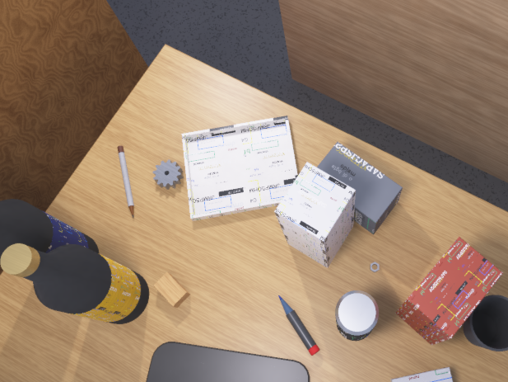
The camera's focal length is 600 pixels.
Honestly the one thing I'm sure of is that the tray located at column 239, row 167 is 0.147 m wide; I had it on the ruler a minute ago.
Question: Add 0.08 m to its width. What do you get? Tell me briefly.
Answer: That comes to 0.227 m.

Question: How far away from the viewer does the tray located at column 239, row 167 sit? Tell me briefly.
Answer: The depth is 0.819 m.

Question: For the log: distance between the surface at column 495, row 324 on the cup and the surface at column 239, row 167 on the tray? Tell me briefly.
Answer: I get 0.387 m.

